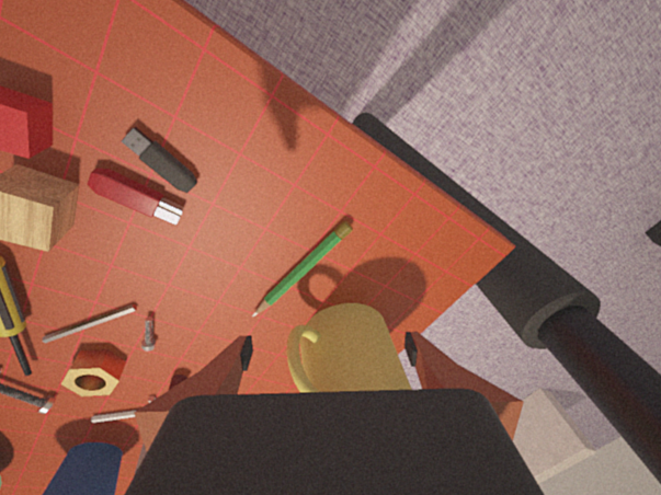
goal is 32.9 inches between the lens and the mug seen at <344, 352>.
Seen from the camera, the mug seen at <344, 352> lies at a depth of 10.4 inches.
